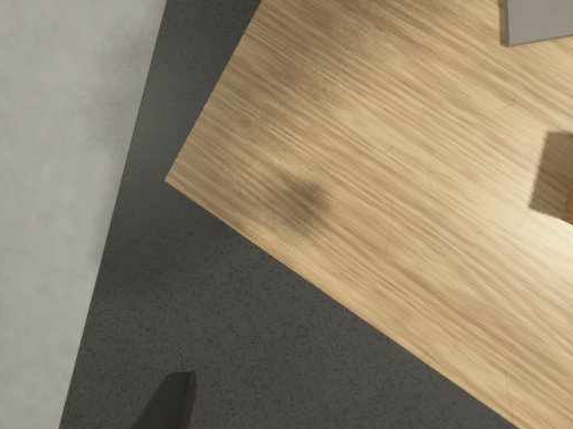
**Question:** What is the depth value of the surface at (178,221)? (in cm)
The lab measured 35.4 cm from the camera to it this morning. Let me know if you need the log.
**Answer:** 35.4 cm.

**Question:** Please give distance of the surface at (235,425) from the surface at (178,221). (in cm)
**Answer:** 17.1 cm.

